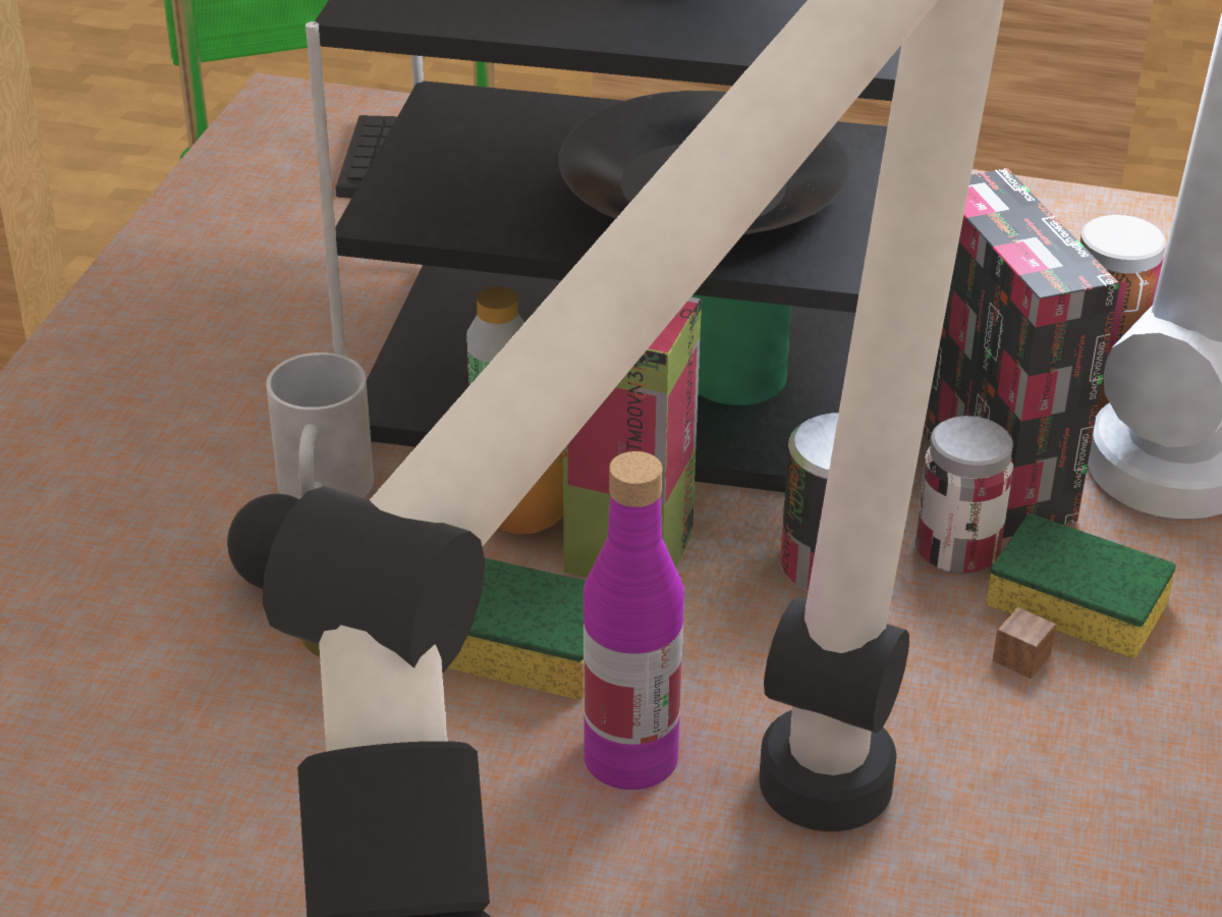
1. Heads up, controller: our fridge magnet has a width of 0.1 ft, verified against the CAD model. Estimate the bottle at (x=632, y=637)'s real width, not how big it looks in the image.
~0.2 ft
